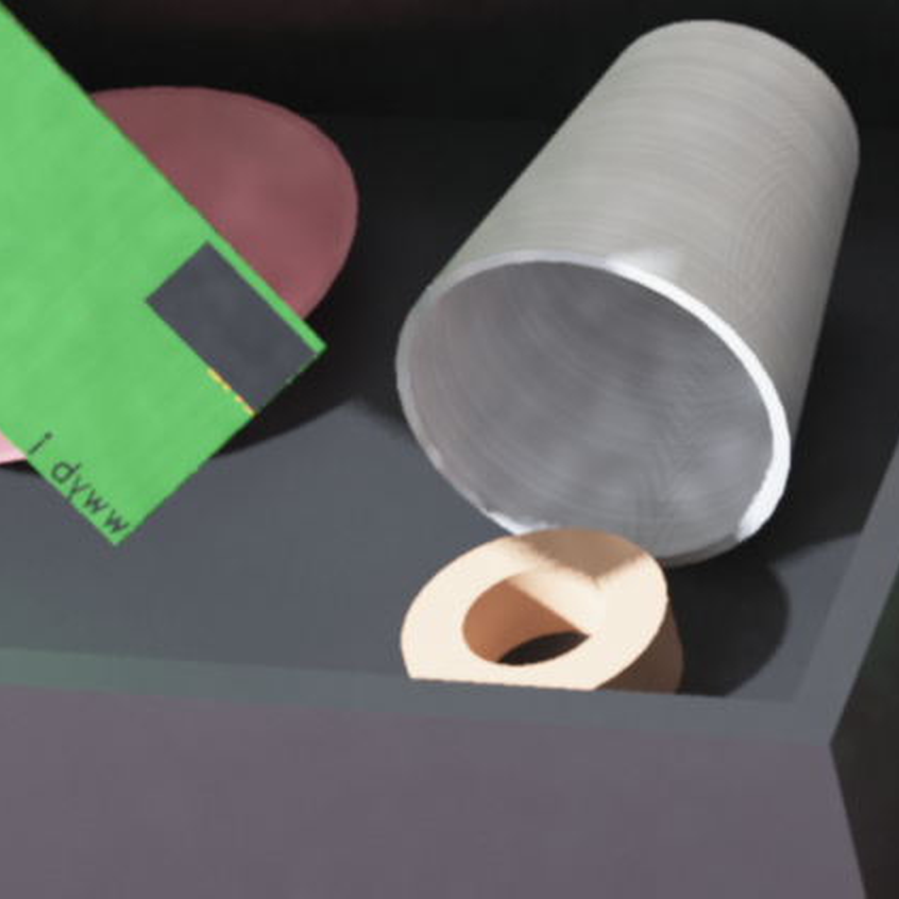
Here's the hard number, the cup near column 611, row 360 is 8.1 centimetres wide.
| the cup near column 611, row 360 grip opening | 8.1 centimetres. |
